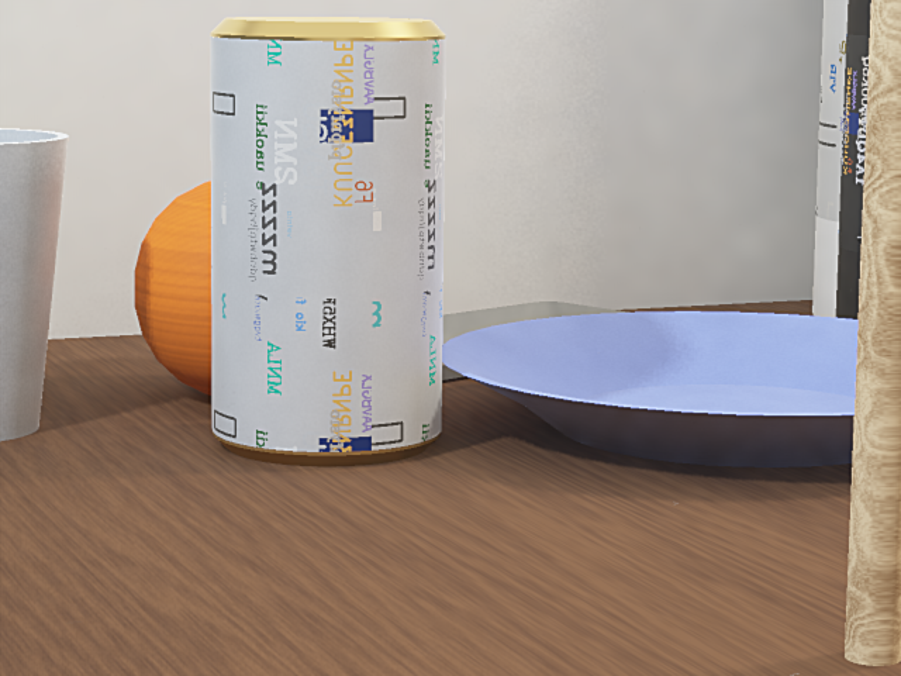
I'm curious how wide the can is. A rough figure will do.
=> about 0.06m
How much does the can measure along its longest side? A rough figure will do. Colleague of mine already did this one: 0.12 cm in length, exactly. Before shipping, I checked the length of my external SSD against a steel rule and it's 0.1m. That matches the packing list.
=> I think there's been a mix-up: it looks like 0.12m, not 0.12 cm.
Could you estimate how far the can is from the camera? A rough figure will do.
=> about 0.62m
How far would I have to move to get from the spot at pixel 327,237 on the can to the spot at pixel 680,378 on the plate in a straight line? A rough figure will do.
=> about 0.17m
